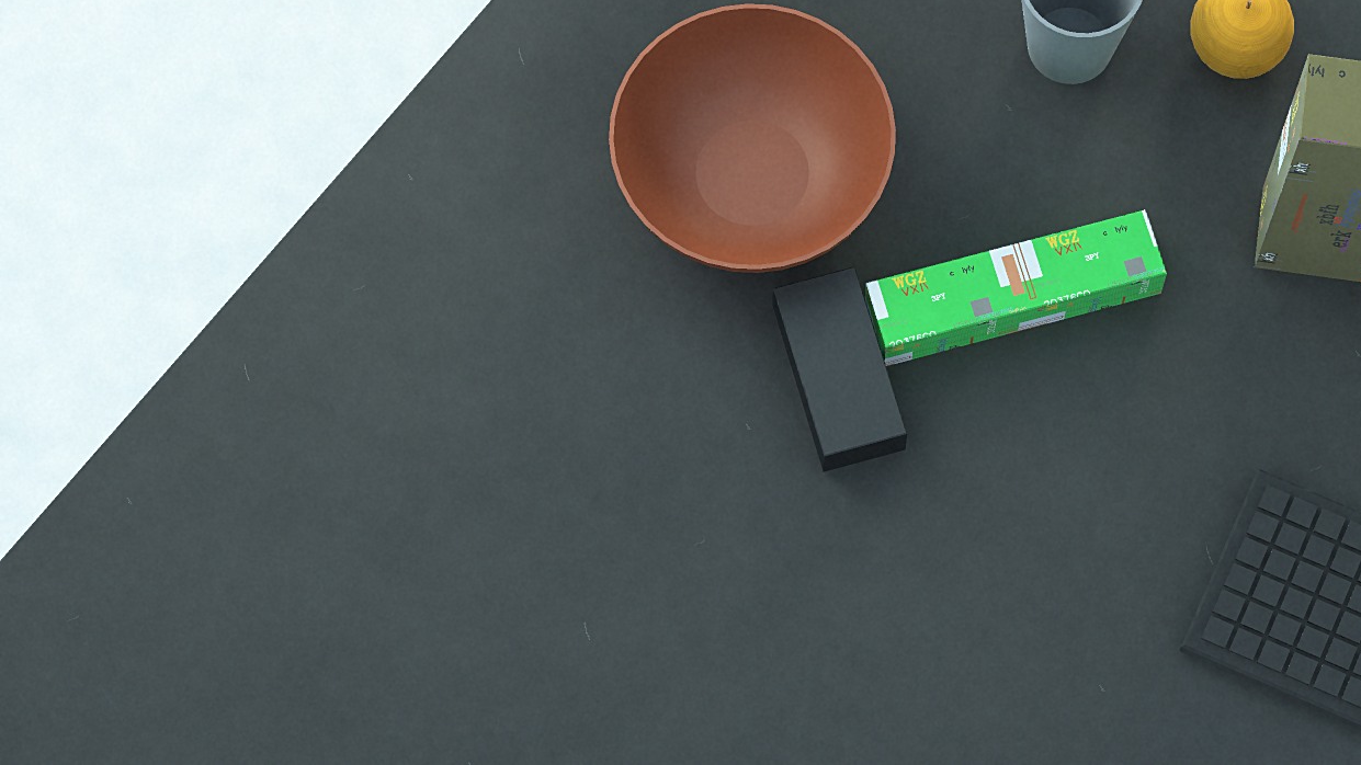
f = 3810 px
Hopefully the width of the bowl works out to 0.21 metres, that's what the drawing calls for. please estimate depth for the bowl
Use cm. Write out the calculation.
Actual span ≈ 18.0 cm
Endpoints: (654, 234), (849, 40)
Span in pixels = √((849 - 654)² + (234 - 40)²) = 275 px
Distance from the camera = focal length · actual span / span in pixels = 3810 · 18.0 / 275 = 249.4 cm
